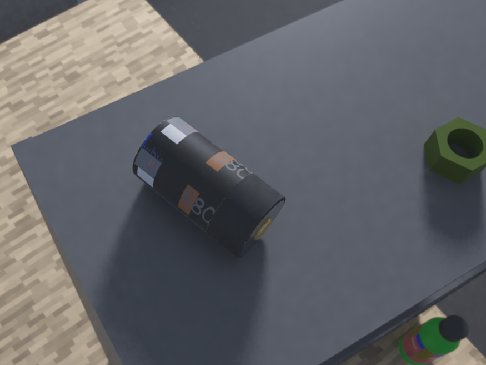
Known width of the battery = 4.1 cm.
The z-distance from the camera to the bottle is 89.3 cm.
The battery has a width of 4.1 cm.
